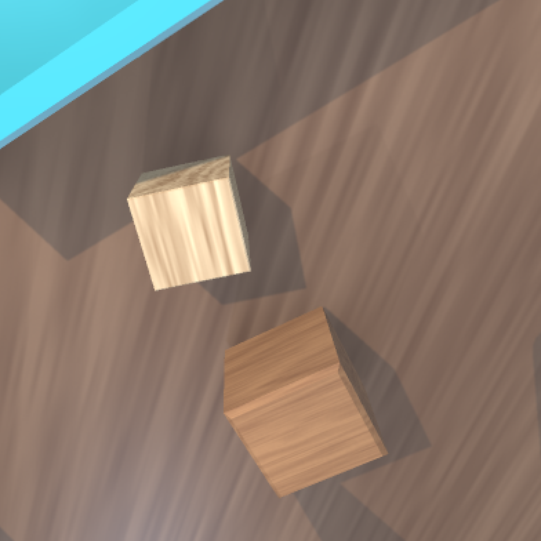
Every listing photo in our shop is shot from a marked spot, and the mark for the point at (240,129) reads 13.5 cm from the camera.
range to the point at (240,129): 13.5 cm.
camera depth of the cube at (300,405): 13.3 cm.
